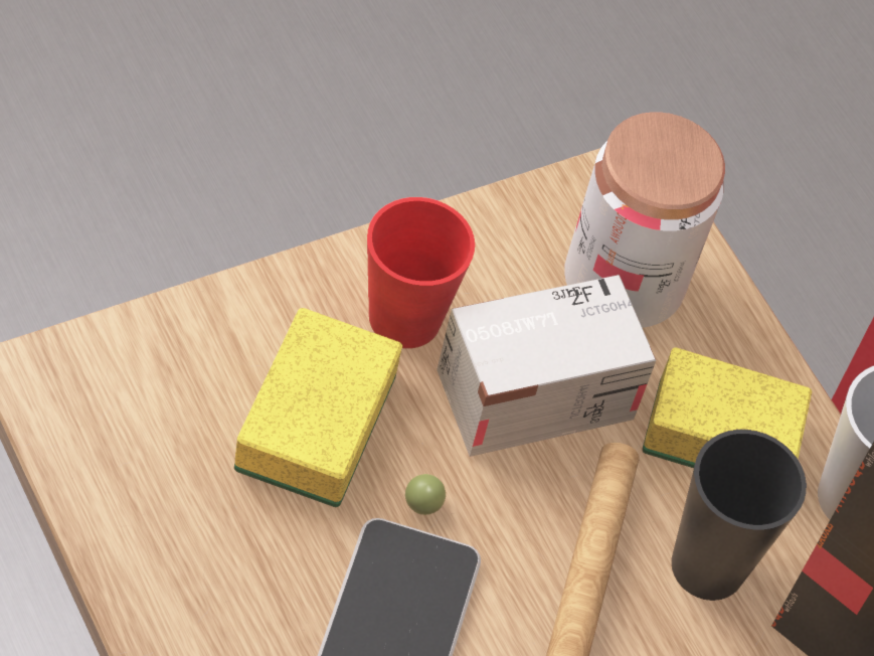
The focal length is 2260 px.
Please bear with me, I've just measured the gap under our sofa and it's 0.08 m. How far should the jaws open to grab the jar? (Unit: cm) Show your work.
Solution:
Distance from the camera ≈ 143.3 cm
Opposite edges: (587, 193), (706, 239)
Span in pixels = √((706 − 587)² + (239 − 193)²) = 128 px
Physical span = distance from the camera × span in pixels / focal length = 143.3 × 128 / 2260 = 8.1 cm
